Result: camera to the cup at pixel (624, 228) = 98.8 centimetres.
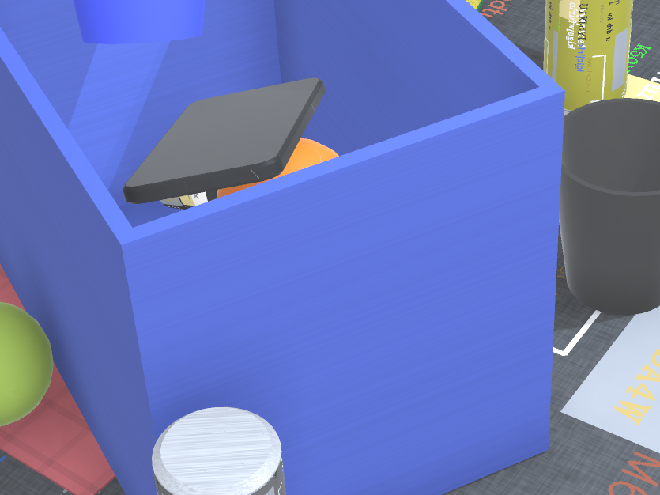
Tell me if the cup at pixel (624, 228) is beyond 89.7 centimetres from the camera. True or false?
true
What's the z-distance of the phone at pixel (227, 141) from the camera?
88.7 centimetres
